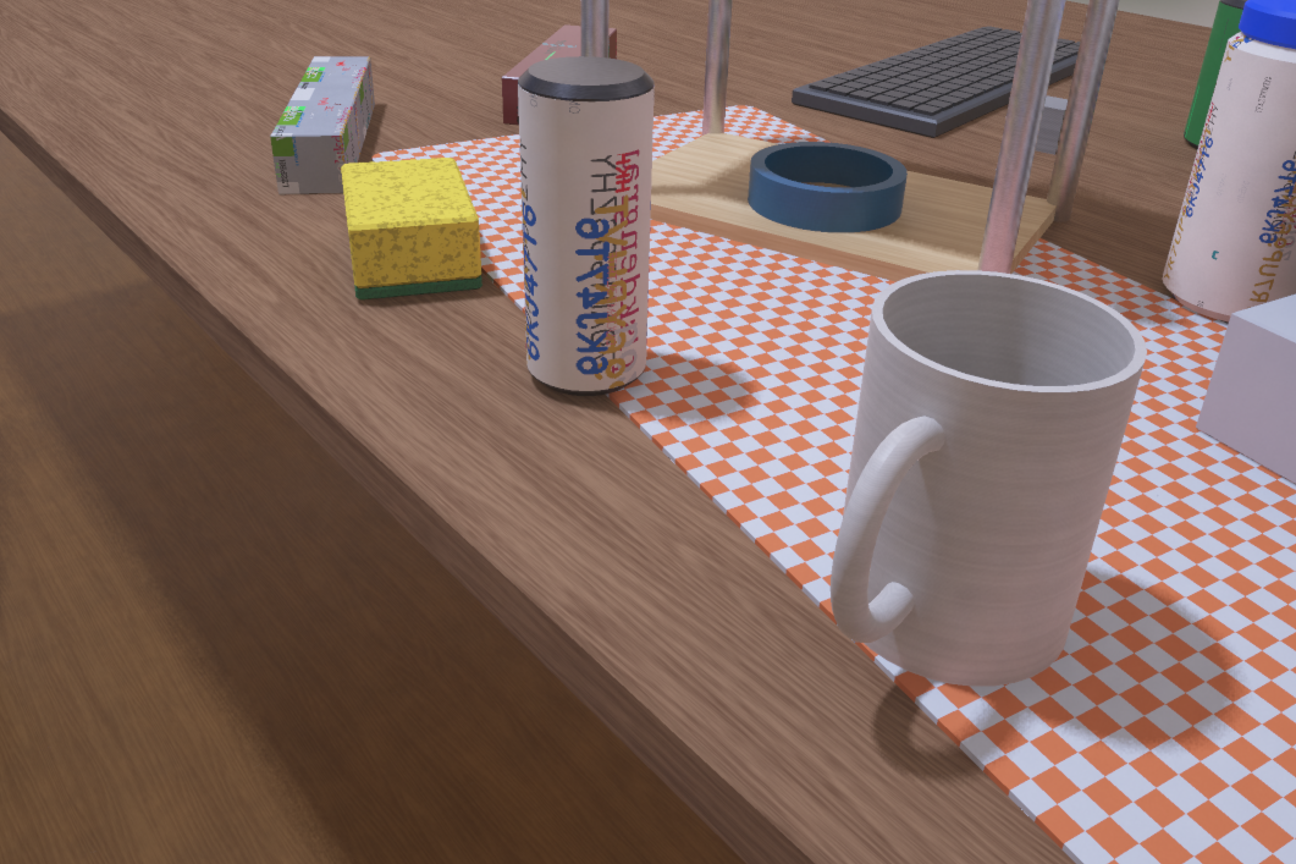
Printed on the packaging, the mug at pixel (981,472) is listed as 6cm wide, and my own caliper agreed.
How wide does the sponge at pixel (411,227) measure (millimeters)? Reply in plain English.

In reality, the sponge at pixel (411,227) is 52 millimeters wide.

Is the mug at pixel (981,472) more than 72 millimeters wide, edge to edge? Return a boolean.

False

